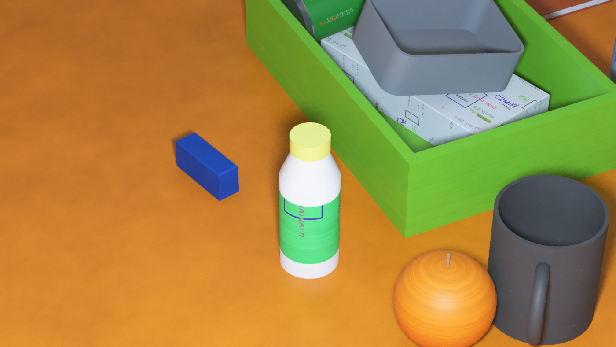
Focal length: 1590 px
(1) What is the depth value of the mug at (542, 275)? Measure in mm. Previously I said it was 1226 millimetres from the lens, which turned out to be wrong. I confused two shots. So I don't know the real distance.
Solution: Around 1096 millimetres.
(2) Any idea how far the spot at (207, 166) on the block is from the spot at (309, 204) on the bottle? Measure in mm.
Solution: Around 139 millimetres.
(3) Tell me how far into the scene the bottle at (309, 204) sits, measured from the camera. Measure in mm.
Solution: Around 1166 millimetres.
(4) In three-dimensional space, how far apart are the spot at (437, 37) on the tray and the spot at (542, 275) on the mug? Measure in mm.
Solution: Around 325 millimetres.
